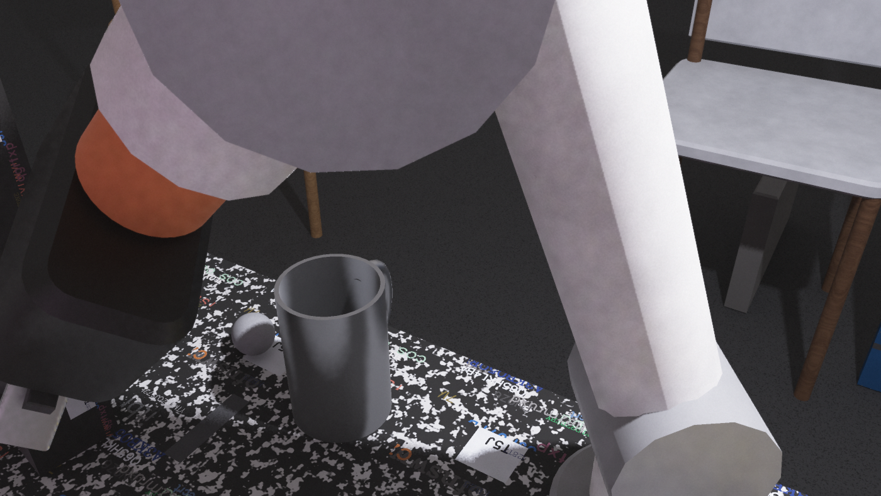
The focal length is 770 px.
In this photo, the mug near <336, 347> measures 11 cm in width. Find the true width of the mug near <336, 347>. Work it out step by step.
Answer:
Real size ~ 11.0 cm (given)
So the width is 11.0 cm.
